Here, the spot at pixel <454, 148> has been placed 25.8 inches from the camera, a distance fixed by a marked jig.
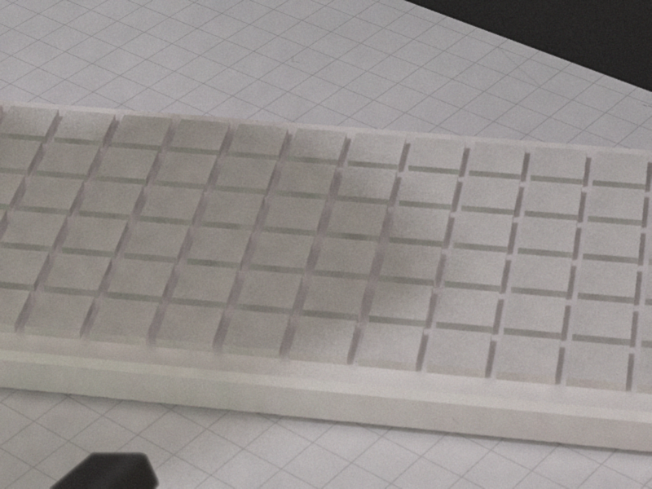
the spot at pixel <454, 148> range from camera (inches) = 25.8
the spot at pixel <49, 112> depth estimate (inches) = 26.7
